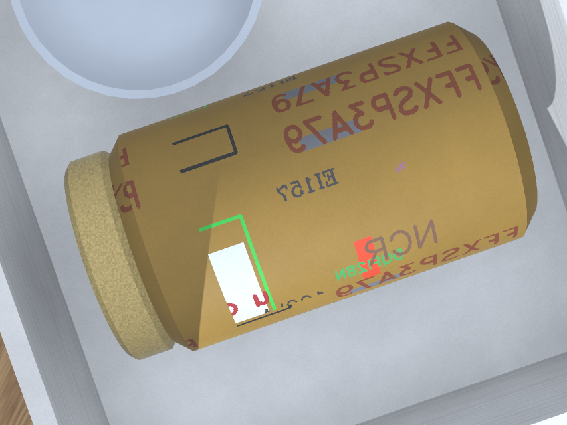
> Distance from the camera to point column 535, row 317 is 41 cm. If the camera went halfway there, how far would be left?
It works out to 20.5 cm.
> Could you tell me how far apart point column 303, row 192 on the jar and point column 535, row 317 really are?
Straight line: 12.7 cm.
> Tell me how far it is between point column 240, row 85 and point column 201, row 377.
It comes to 10.9 cm.
